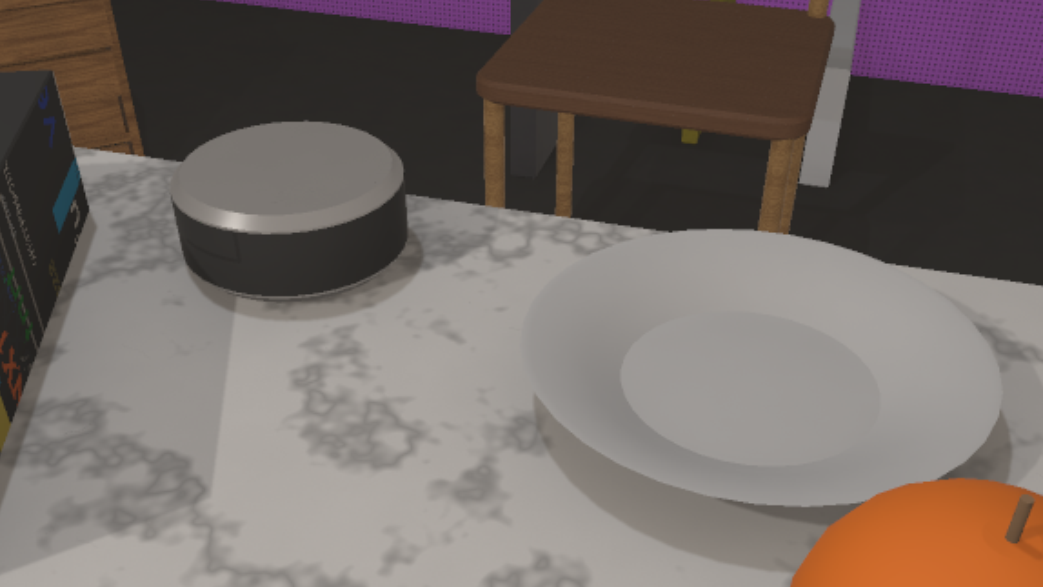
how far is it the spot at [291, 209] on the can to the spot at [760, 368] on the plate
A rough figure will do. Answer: ~7 inches
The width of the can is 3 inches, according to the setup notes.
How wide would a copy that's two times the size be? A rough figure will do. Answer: 6 inches
